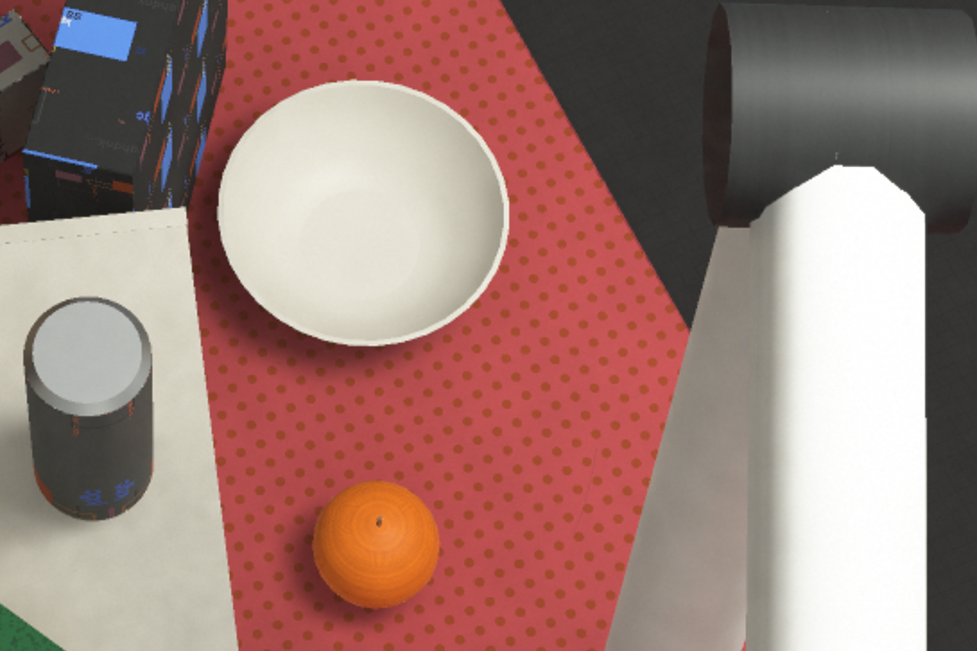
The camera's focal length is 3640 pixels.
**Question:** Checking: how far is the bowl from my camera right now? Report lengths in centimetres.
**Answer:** 199

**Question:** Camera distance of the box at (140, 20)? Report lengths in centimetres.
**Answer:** 173

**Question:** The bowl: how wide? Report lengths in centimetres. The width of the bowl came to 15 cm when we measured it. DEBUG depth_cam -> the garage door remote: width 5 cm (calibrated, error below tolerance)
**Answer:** 15

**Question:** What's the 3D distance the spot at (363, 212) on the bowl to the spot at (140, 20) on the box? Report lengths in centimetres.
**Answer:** 30

